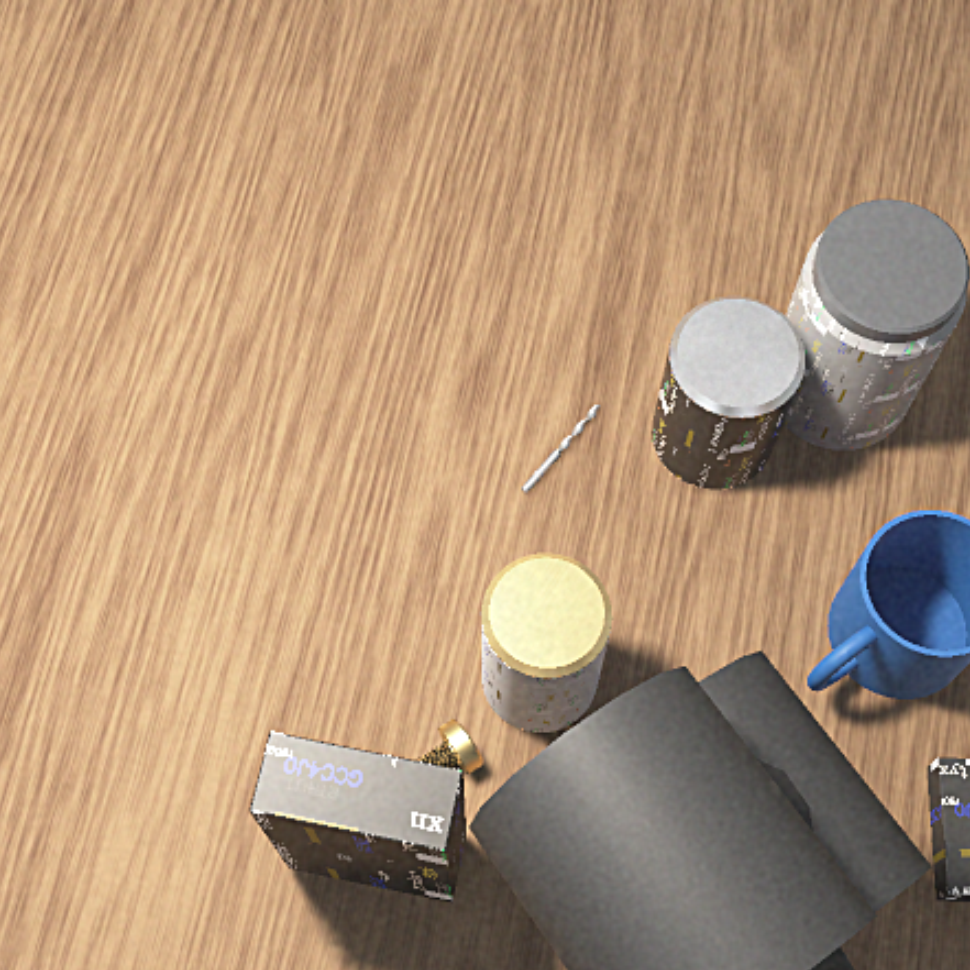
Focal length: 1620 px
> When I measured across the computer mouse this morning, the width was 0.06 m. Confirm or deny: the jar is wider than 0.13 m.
no
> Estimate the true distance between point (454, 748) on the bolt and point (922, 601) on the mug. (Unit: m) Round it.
About 0.29 m, straight-line.
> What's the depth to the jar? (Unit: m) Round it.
Looks like 0.84 m.
